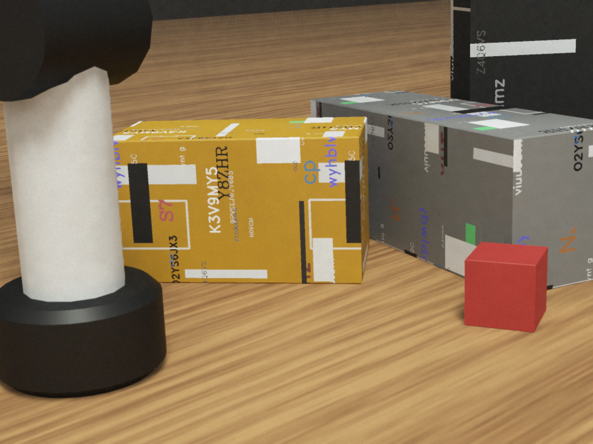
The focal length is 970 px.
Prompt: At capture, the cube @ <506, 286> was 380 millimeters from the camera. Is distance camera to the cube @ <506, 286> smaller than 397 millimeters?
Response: yes

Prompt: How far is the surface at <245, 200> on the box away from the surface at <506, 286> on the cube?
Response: roughly 128 millimeters

